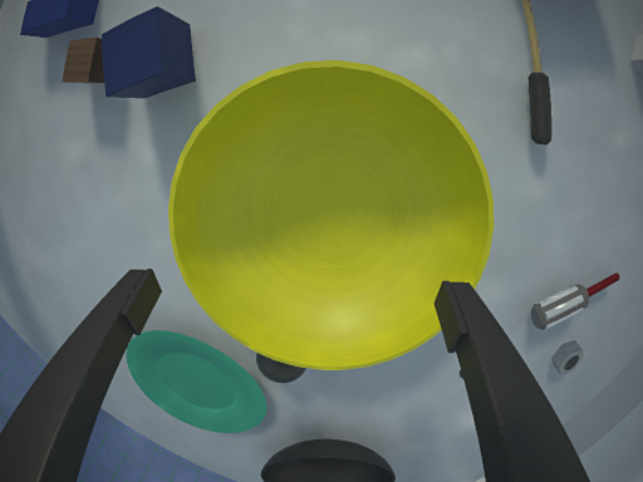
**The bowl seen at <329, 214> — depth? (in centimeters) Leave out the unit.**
18.5

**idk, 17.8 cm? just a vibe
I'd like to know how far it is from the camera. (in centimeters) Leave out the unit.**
18.5

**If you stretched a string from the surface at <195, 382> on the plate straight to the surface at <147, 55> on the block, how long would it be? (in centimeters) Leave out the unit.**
27.8

